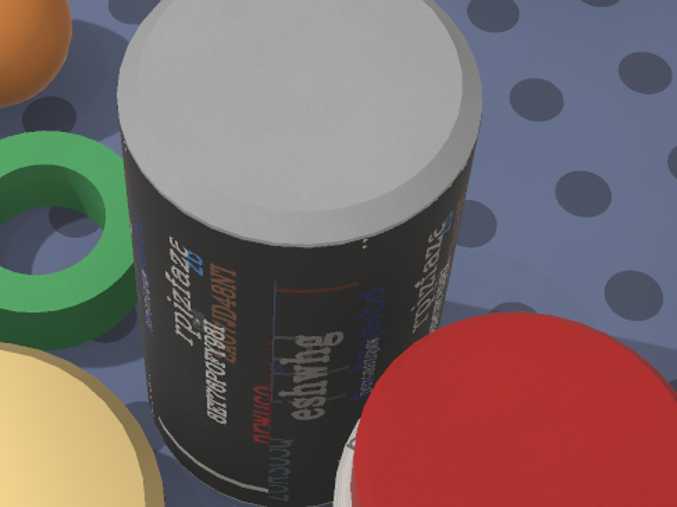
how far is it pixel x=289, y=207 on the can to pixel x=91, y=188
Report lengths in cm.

around 13.8 centimetres

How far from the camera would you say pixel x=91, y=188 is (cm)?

around 40.9 centimetres

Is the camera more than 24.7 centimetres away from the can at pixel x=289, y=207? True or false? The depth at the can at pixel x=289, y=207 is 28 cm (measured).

true

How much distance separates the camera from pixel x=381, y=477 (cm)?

around 27.1 centimetres

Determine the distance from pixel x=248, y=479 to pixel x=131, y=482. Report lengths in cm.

around 3.1 centimetres

